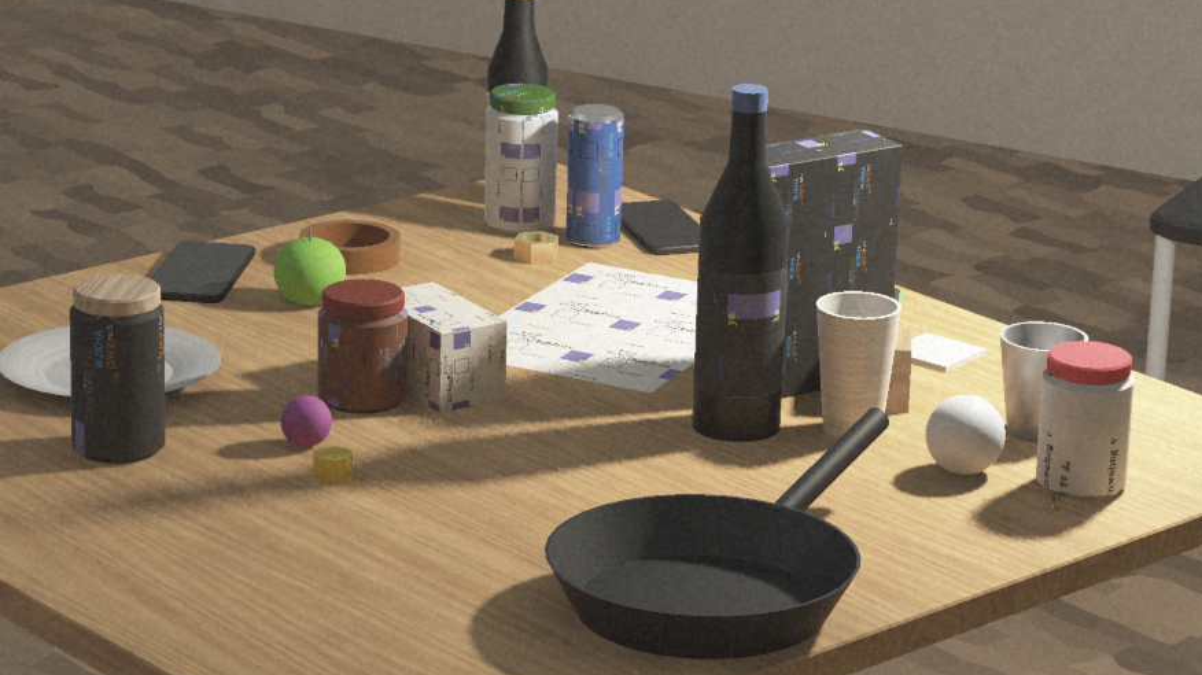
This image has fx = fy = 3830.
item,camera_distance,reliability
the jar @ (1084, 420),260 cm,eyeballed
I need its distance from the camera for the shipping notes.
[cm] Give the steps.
Physical size ≈ 7.3 cm
Endpoints: (1040, 417), (1129, 424)
Size in the image = √((1129 − 1040)² + (424 − 417)²) = 89 px
Depth = focal length × physical size / size in the image = 3830 × 7.3 / 89 = 314.1 cm
